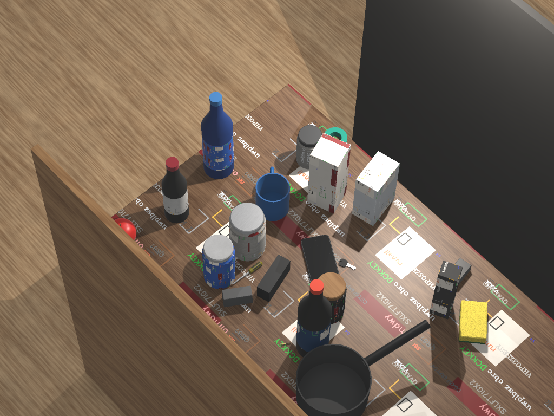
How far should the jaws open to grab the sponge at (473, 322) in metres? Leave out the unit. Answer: 0.06
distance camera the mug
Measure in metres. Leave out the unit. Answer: 3.59
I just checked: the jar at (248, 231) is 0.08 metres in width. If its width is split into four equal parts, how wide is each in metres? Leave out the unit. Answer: 0.02
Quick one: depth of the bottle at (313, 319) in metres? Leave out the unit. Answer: 3.02
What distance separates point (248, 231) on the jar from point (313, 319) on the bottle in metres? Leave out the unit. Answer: 0.28
